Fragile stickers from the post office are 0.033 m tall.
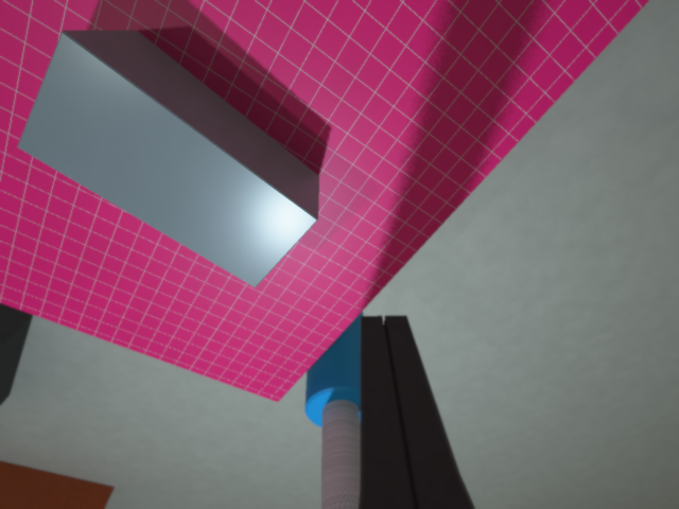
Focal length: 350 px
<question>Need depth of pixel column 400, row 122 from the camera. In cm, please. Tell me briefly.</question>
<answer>Looks like 27.3 cm.</answer>
